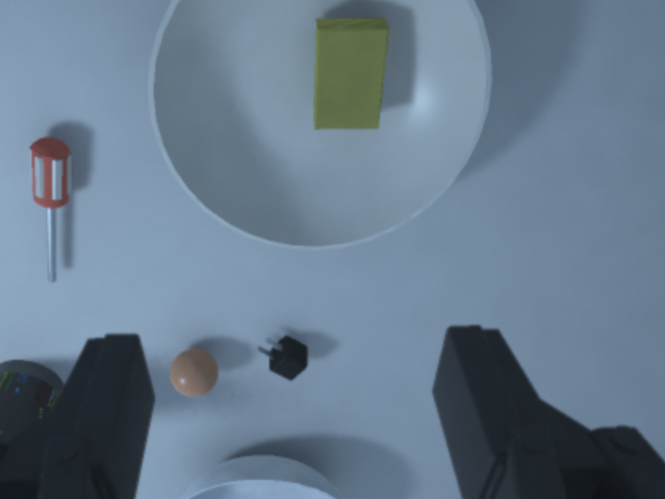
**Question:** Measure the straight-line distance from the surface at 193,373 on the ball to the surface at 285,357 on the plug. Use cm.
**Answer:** 7.9

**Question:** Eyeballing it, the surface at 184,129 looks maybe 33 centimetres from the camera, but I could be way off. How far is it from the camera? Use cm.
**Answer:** 33.9

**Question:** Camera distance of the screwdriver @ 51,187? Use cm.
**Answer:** 35.8

